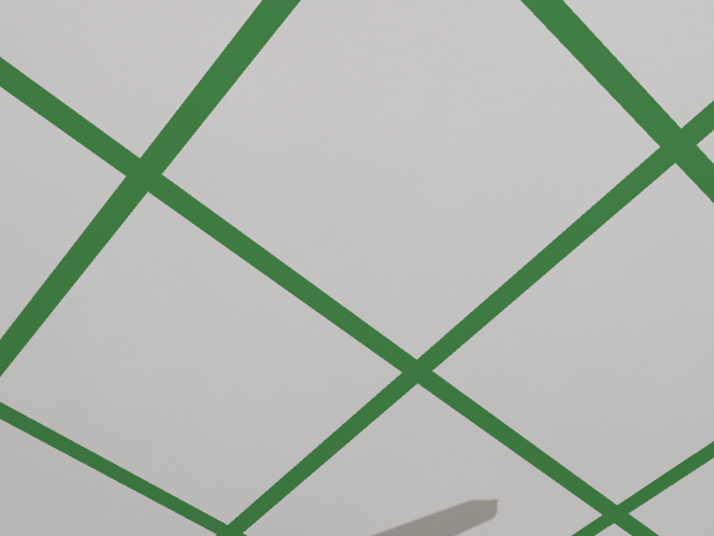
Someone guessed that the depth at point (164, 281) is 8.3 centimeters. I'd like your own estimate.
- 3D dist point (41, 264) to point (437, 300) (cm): 6.6
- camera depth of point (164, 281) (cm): 11.9
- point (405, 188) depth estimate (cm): 11
